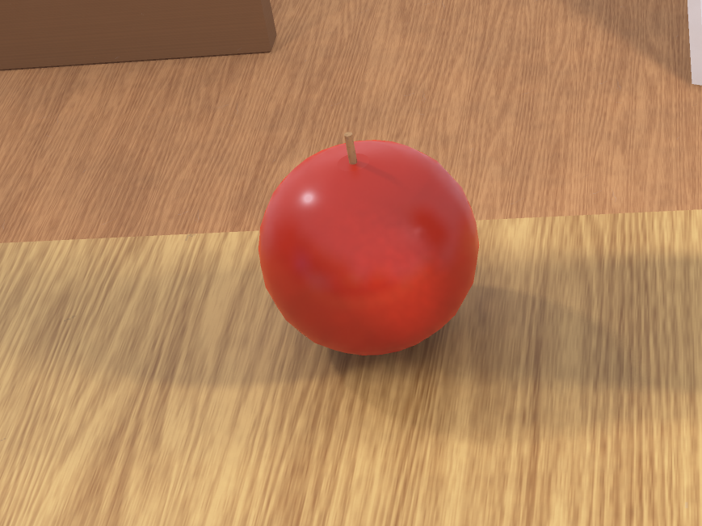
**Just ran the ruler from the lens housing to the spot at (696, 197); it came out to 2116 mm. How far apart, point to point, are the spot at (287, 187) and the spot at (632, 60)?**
1754 mm

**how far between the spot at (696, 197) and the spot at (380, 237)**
1493 mm

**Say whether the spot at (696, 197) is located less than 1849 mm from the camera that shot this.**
no

